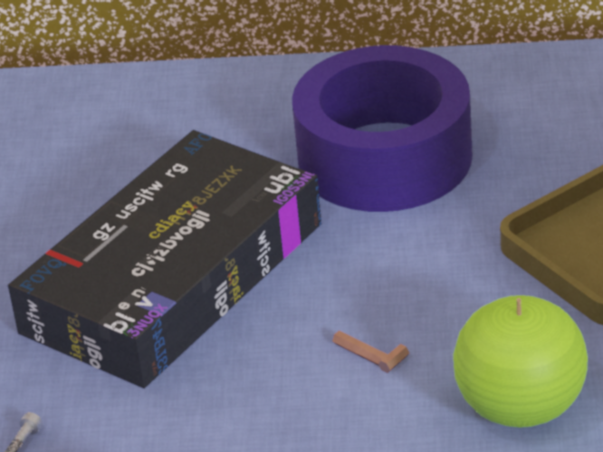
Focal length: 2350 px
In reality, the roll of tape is 0.11 m wide.
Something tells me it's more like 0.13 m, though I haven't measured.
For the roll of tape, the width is 0.11 m.
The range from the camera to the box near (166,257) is 1.35 m.
